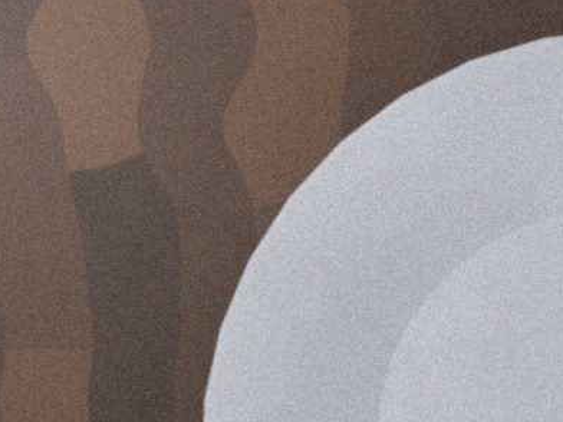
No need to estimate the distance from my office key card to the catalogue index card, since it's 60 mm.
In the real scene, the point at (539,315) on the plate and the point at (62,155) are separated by 172 mm, point to point.
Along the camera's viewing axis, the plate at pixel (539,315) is 206 mm out.
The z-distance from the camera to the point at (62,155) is 224 mm.
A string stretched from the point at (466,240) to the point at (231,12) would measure 110 mm.
